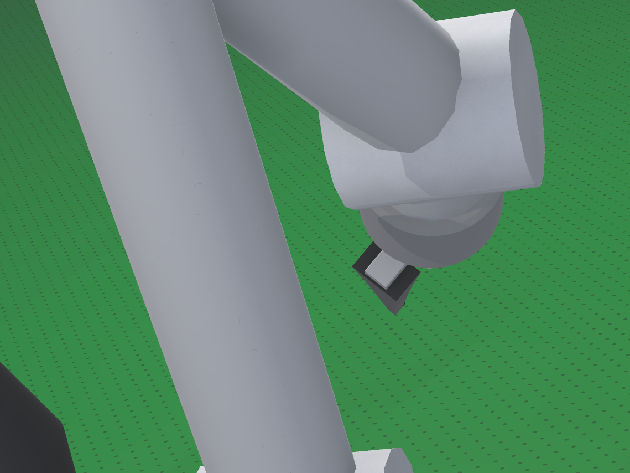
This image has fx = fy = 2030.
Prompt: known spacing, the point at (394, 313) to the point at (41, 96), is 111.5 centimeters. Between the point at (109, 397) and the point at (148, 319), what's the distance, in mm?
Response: ~124 mm.

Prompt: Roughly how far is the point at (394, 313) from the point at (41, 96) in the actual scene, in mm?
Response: 1115 mm.

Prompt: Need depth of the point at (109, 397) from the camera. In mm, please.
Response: ~1214 mm.

